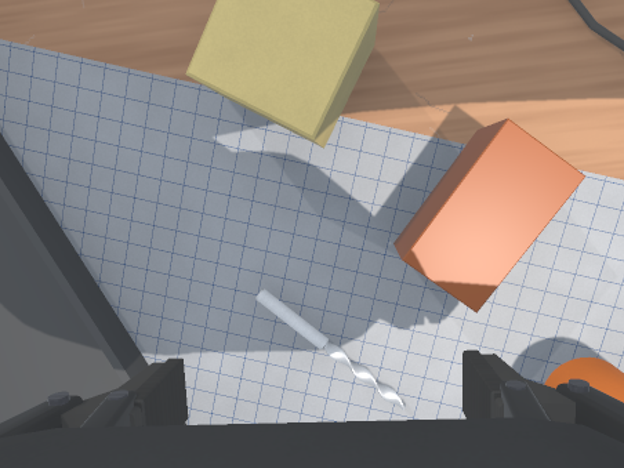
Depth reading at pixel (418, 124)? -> Around 17.9 cm.
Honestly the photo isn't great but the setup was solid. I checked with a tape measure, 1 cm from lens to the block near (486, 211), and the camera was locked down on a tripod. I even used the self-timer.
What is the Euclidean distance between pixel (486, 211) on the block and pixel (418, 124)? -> About 5.3 cm.
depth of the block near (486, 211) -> I think there's been a mix-up: it looks like 14.3 cm, not 1 cm.
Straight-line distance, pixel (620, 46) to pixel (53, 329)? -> Around 26.2 cm.
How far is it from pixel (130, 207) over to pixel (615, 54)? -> Just about 20.6 cm.
